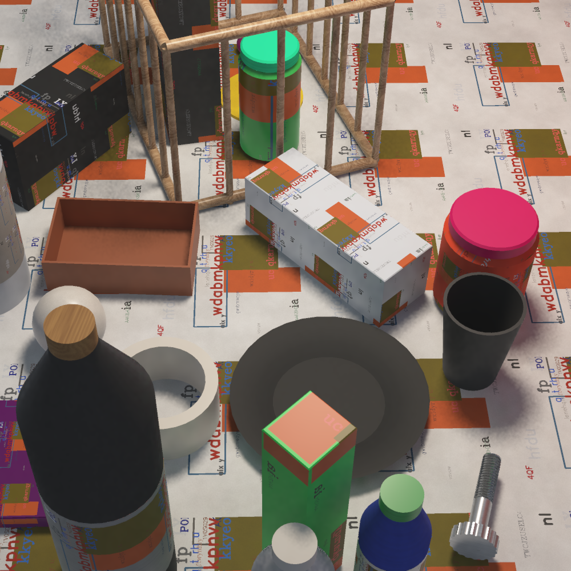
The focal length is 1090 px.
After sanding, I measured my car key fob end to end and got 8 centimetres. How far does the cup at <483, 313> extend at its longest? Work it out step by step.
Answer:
Distance ≈ 97.3 cm
Endpoints: (483, 388), (485, 272)
Apparent size = √((485 - 483)² + (388 - 272)²) = 116 px
Physical size = distance × apparent size / focal length = 97.3 × 116 / 1090 = 10.4 cm
